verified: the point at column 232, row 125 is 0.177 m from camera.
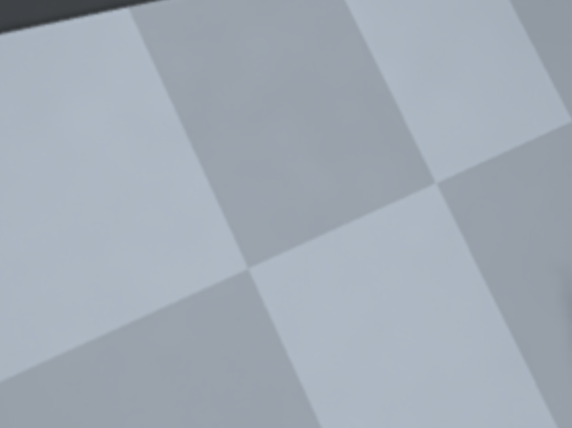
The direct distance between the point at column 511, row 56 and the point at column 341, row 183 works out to 0.068 m.
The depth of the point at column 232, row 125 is 0.177 m.
